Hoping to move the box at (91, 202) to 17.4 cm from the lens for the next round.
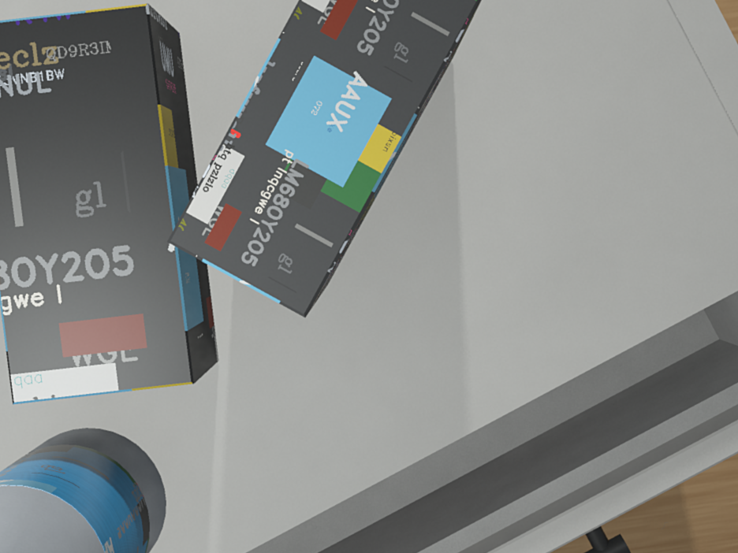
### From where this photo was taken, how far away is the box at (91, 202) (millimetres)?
459 mm

